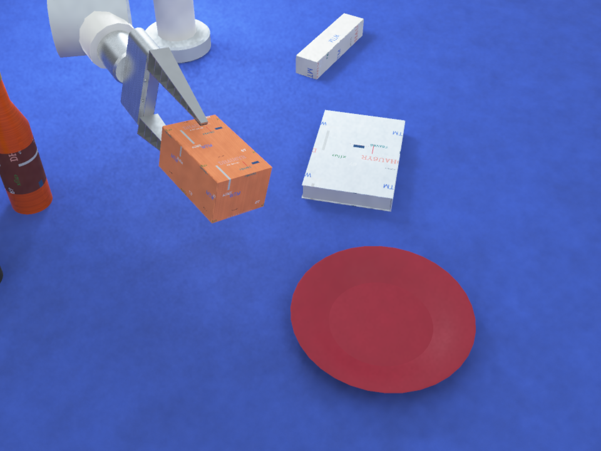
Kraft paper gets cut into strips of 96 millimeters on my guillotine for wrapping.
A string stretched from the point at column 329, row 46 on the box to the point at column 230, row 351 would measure 697 millimeters.
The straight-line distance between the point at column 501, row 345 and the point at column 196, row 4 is 1034 millimeters.
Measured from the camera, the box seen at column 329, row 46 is 1294 millimeters away.
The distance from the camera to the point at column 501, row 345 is 848 millimeters.
